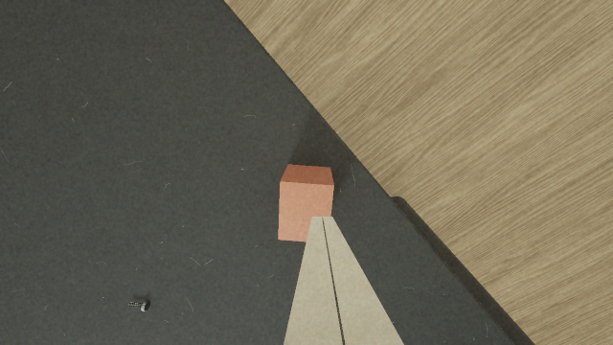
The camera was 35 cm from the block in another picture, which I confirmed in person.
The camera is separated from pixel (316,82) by 80.4 cm.
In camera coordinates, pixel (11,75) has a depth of 22.6 cm.
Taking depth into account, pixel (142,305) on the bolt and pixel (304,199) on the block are 27.3 cm apart.
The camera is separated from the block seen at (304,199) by 19.1 cm.
